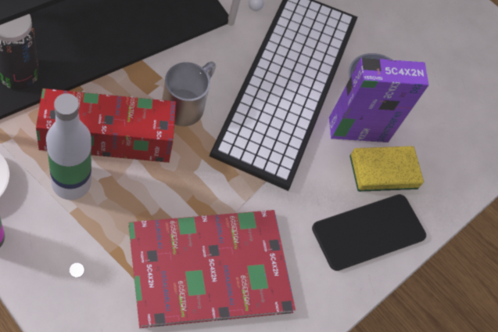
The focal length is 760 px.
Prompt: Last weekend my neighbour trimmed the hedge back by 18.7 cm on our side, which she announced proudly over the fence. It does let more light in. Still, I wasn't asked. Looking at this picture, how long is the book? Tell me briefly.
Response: 21.5 cm, roughly.

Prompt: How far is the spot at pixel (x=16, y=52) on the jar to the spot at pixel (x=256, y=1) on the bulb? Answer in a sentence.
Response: The distance is about 43.7 cm.

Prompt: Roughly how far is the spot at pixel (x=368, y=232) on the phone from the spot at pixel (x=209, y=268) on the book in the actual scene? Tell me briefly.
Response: Around 24.6 cm.

